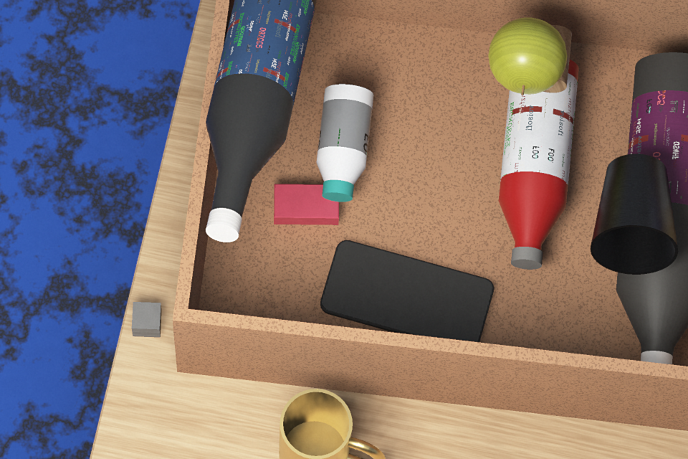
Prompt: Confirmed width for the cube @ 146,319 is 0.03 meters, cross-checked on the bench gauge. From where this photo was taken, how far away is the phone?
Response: ~3.13 meters

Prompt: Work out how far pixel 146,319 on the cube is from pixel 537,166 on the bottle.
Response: ~0.44 meters

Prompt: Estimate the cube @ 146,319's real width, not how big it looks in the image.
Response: 0.03 meters

